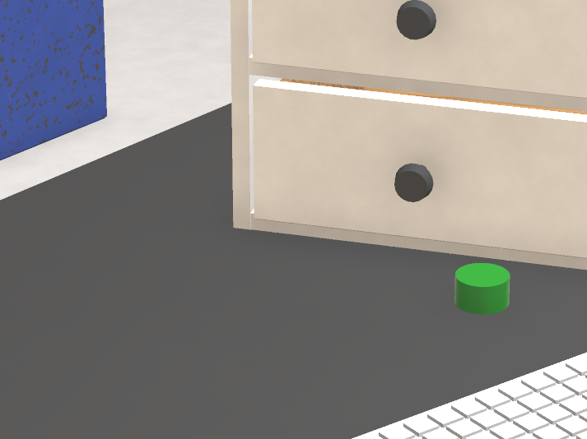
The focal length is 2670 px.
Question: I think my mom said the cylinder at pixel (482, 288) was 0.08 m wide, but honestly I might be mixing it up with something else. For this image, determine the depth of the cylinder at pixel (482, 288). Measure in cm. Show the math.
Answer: Actual size ≈ 3.7 cm
Opposite edges: (454, 288), (509, 288)
Size in pixels = 509 - 454 = 55 px
Distance = focal length * actual size / size in pixels = 2670 * 3.7 / 55 = 179.6 cm
